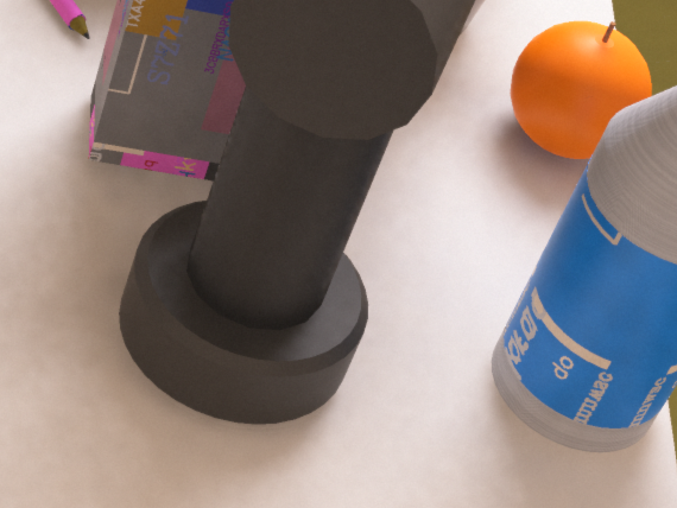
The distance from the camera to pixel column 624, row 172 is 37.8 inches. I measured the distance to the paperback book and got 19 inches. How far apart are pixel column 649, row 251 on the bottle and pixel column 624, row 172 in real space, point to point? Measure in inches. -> 1.5 inches
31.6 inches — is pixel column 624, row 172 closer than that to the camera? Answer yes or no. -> No
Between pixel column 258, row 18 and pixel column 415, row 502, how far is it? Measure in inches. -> 10.9 inches
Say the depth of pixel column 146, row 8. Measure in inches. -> 40.7 inches
